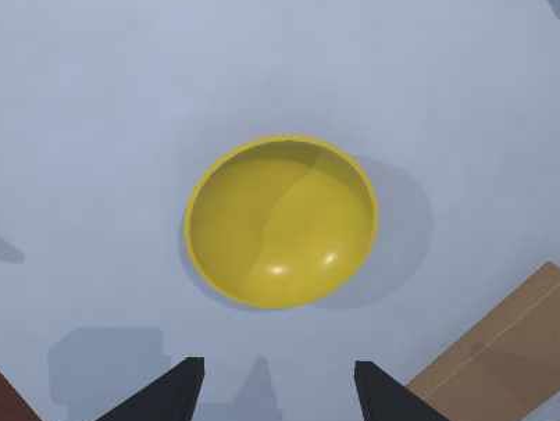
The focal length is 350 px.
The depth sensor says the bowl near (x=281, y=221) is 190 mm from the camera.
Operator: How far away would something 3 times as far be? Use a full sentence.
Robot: Going by the figure you gave, it's 570 mm.
